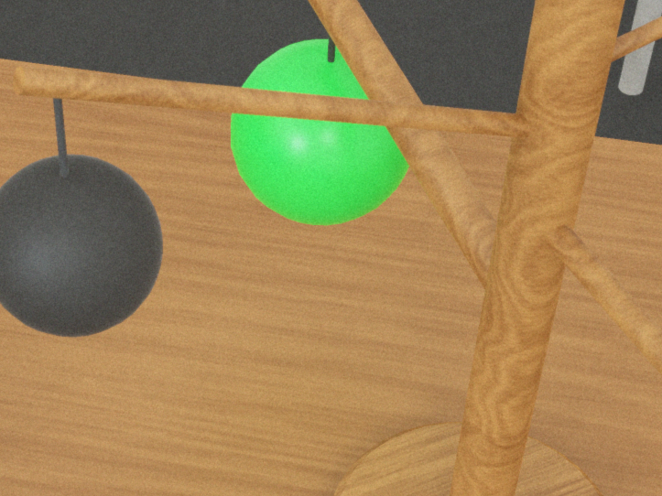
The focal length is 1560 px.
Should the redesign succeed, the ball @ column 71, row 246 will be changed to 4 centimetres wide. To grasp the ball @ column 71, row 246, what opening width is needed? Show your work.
Depth ≈ 35.6 cm
Opposite edges: (6, 181), (136, 311)
Size in the image = √((136 − 6)² + (311 − 181)²) = 184 px
Real size = depth × size in the image / focal length = 35.6 × 184 / 1560 = 4.2 cm
